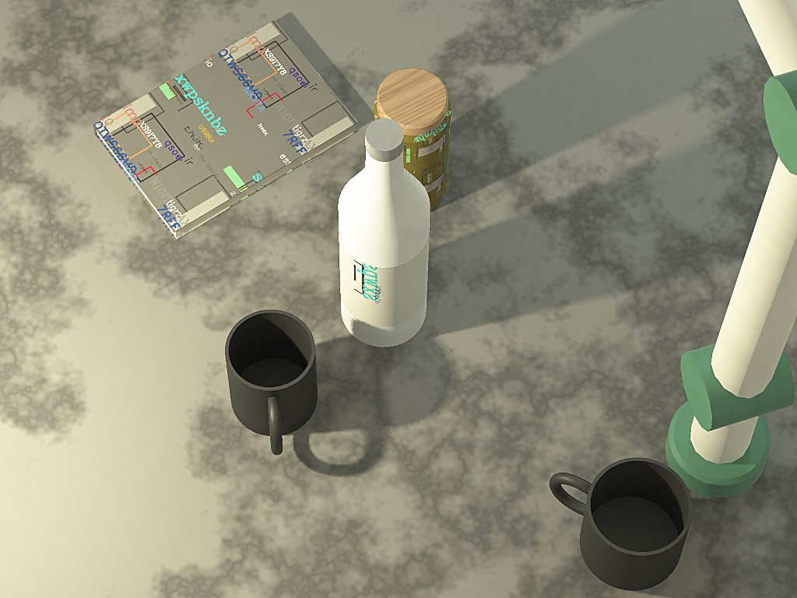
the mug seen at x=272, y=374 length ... 0.12 metres
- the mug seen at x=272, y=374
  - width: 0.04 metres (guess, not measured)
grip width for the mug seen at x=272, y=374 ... 0.07 metres
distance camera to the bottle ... 2.03 metres
